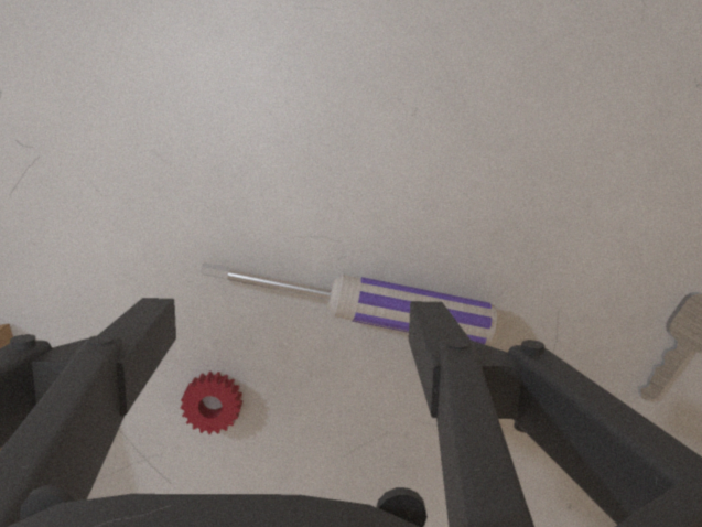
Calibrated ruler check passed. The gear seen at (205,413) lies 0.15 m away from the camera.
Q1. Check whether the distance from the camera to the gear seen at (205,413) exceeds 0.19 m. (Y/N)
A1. N

